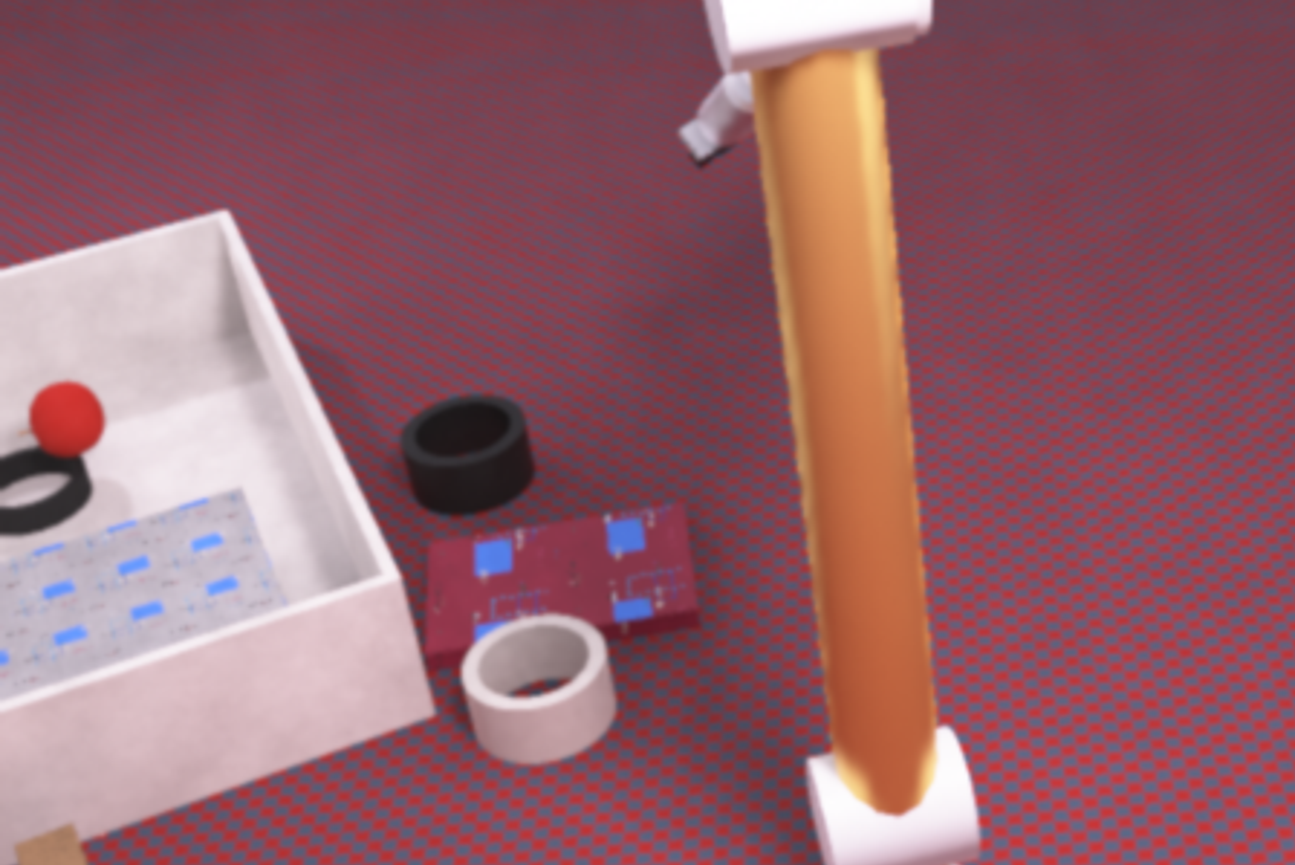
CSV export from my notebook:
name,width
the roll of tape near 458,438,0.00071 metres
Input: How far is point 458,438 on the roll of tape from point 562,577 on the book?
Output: around 0.22 metres
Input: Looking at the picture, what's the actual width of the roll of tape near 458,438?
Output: I think there's been a mix-up: it looks like 0.09 metres, not 0.00071 metres.
